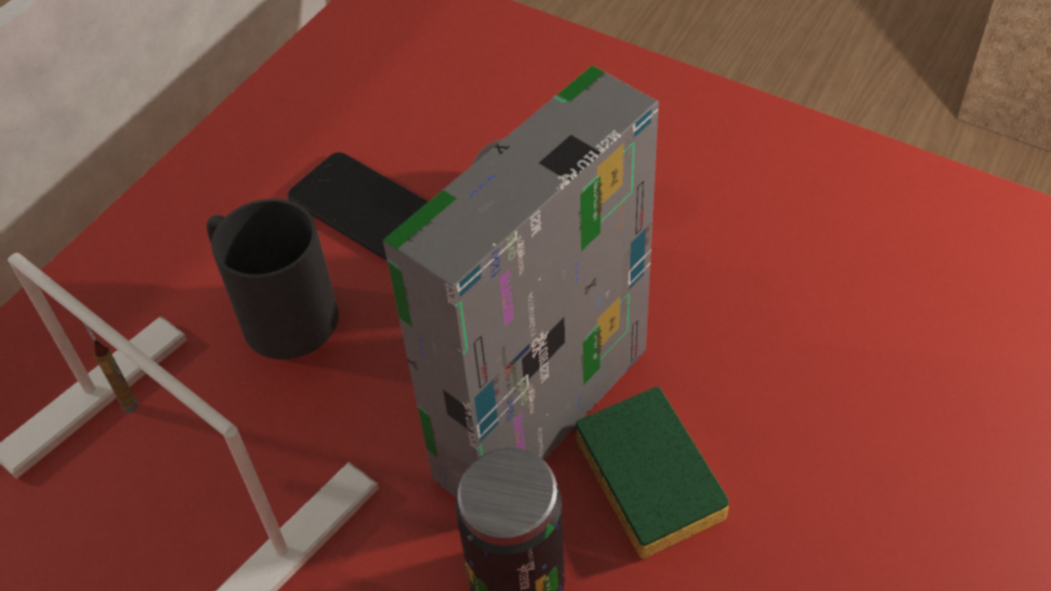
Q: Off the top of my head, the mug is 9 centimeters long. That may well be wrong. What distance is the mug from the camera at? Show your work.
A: Actual span ≈ 13.1 cm
Opposite edges: (251, 203), (304, 354)
Span in the image = sqrt((304 - 251)^2 + (354 - 203)^2) = 160 px
Focal length ≈ 1220 px
Depth = focal length * actual span / span in the image = 1220 * 13.1 / 160 = 99.9 cm
